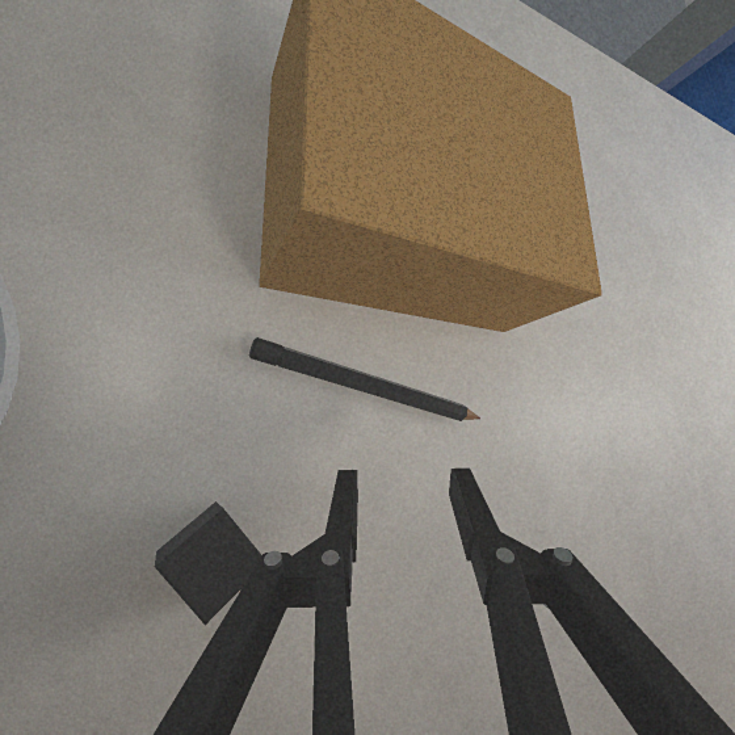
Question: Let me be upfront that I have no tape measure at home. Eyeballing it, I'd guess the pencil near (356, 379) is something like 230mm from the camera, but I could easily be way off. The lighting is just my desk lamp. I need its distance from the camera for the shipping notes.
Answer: 181mm.

